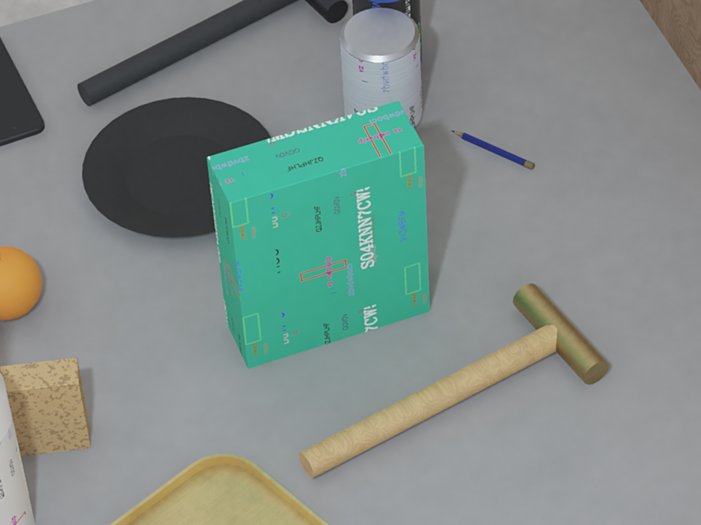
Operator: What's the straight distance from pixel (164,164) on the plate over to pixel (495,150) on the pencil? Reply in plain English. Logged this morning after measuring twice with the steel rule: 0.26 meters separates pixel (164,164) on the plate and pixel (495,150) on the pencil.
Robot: Measured in 3D, the distance from pixel (164,164) on the plate to pixel (495,150) on the pencil is 0.26 meters.
